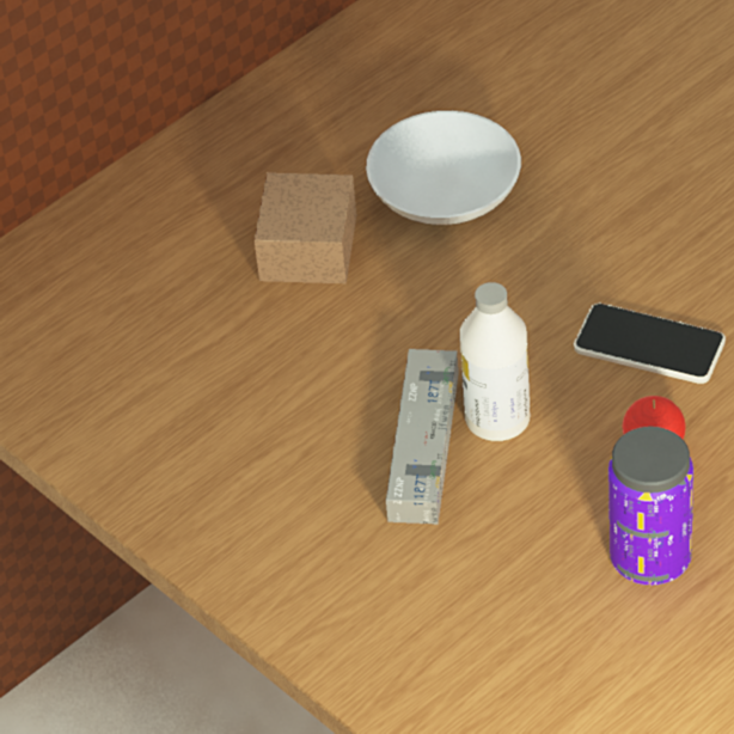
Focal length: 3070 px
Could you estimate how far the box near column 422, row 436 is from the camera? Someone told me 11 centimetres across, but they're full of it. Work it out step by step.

True span ~ 5.2 cm
Opposite edges: (396, 433), (448, 440)
Span in pixels = sqrt((448 - 396)**2 + (440 - 433)**2) = 52 px
Distance from the camera = focal length * true span / span in pixels = 3070 * 5.2 / 52 = 307.0 cm
